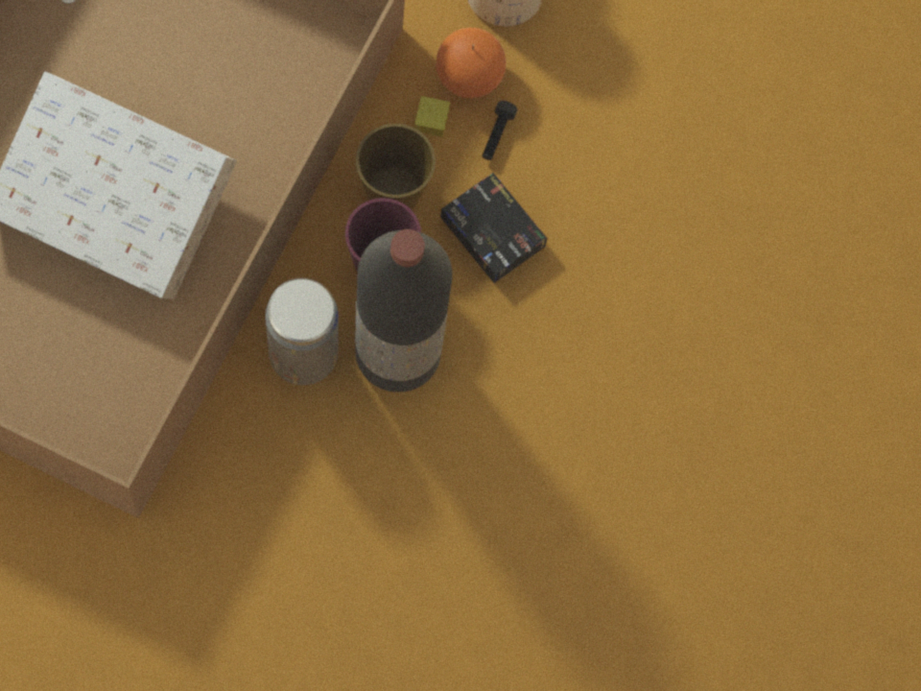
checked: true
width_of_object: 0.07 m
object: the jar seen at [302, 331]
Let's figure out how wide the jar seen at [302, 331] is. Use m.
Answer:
0.07
